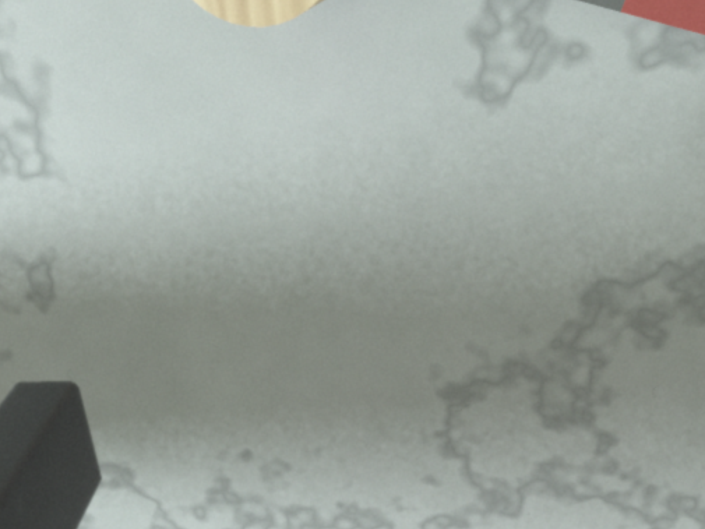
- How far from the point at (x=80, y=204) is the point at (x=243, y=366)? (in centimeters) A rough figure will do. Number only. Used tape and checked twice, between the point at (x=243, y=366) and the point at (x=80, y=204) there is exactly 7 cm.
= 7
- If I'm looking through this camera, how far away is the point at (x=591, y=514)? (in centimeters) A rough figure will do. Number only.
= 24
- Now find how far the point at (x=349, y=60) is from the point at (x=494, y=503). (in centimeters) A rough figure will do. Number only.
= 15
